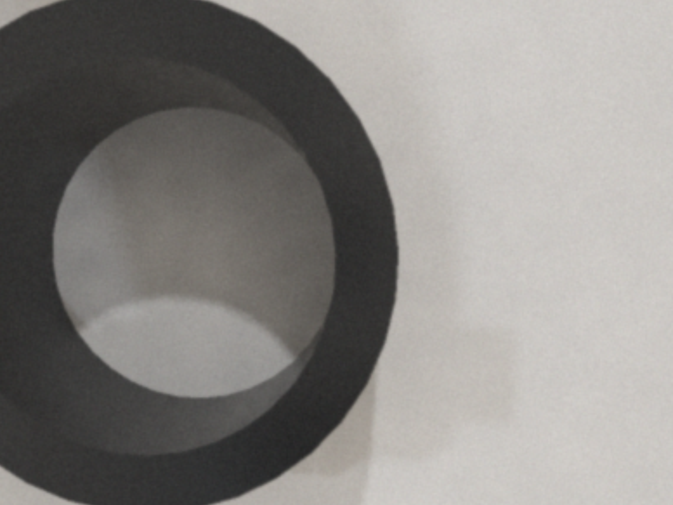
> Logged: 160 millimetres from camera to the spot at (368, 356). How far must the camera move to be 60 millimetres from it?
That would be 100 millimetres.
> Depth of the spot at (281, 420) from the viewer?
That's 161 millimetres.
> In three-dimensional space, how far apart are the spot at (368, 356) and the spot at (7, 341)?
101 millimetres
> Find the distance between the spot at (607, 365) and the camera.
It's 220 millimetres away.
